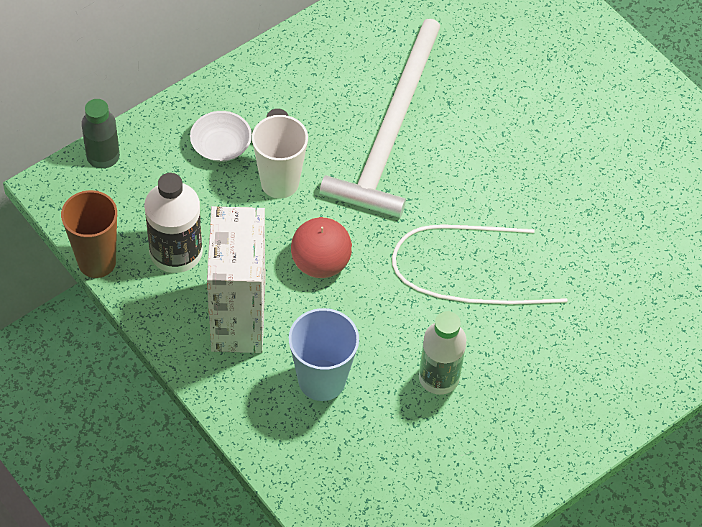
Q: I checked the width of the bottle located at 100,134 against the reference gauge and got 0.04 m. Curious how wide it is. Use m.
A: 0.04
